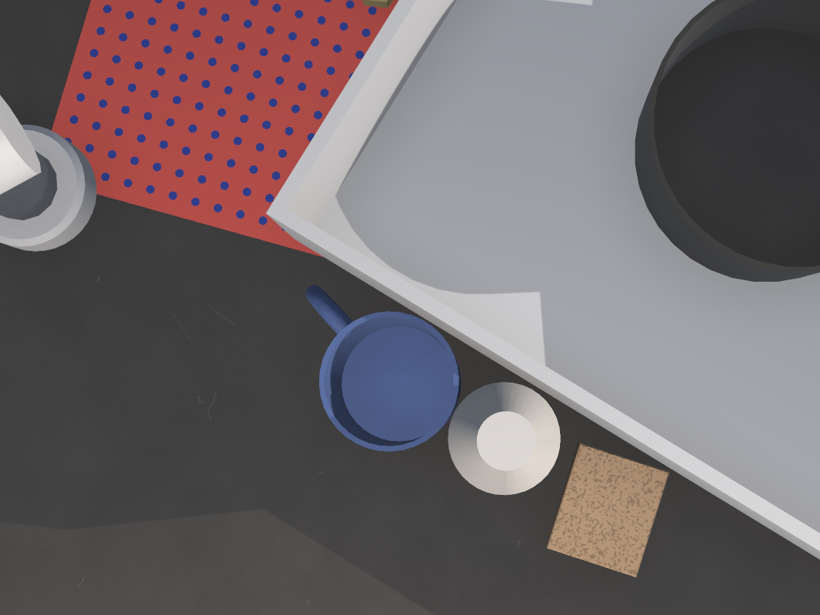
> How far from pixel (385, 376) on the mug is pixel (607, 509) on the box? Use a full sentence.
Going straight from pixel (607, 509) on the box to pixel (385, 376) on the mug covers 16.1 cm.
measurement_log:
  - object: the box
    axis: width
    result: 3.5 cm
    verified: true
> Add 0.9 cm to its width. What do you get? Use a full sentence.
Going by the figure you gave, it's 4.4 cm.
